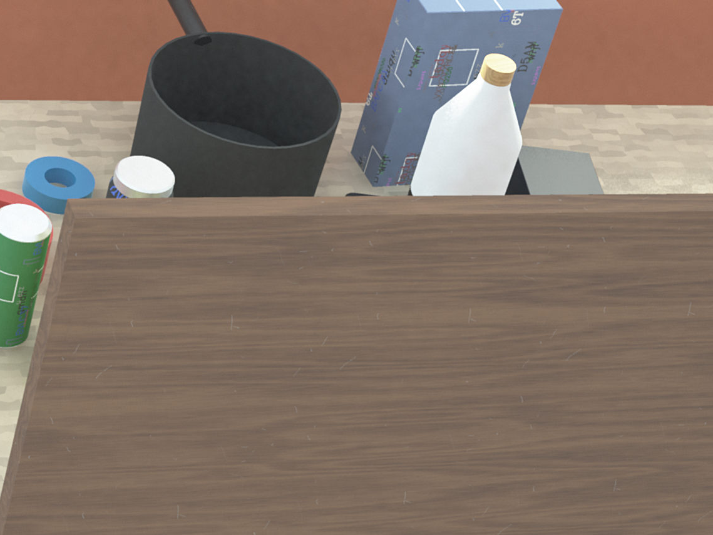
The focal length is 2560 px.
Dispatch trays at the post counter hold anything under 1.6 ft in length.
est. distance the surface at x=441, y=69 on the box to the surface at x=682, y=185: 1.2 ft
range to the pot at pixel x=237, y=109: 8.9 ft
